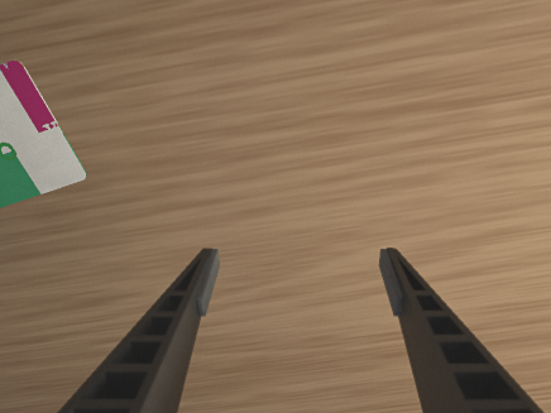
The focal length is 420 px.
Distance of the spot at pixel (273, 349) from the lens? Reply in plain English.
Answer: 23.1 cm, roughly.
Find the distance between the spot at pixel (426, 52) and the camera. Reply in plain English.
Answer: 16.1 cm.
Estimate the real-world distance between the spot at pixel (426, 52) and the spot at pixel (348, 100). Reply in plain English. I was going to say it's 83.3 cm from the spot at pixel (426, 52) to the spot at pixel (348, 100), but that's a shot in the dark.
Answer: Straight line: 3.6 cm.
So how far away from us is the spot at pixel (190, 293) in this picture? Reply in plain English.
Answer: It's roughly 10.6 cm from the lens.
